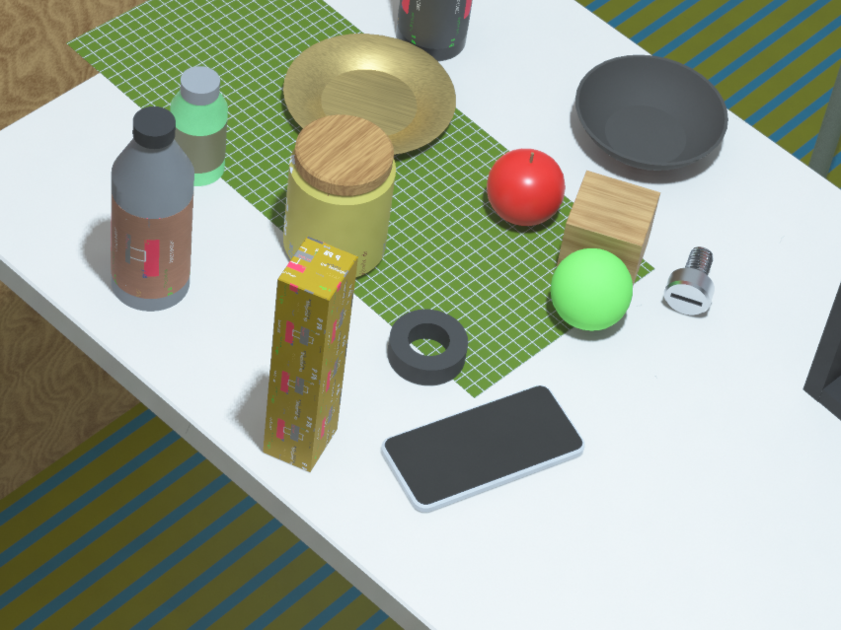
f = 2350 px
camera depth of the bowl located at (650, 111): 2.01 m
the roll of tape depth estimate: 1.76 m
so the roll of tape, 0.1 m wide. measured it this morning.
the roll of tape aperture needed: 0.1 m
